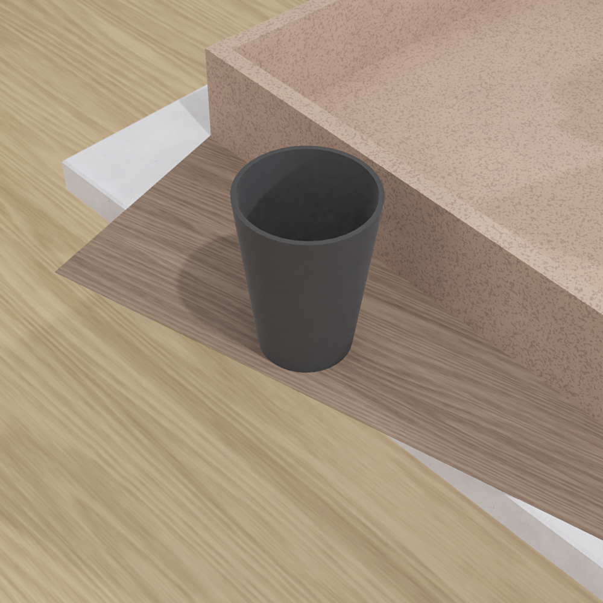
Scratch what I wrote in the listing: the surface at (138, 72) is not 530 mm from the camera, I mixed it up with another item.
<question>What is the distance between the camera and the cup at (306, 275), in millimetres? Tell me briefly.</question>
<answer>Around 562 mm.</answer>
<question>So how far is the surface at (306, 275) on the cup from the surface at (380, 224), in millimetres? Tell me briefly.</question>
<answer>They're about 132 mm apart.</answer>
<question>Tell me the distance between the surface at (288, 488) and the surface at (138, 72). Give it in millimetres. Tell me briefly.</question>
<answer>I'd say 978 mm.</answer>
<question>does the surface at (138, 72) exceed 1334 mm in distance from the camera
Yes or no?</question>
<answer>Yes.</answer>
